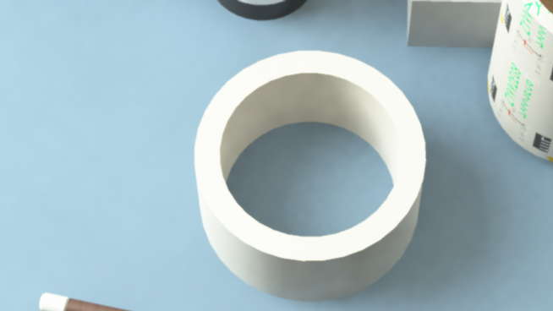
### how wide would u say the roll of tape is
9.4 centimetres.

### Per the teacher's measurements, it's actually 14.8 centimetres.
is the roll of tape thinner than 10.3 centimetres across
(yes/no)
No.

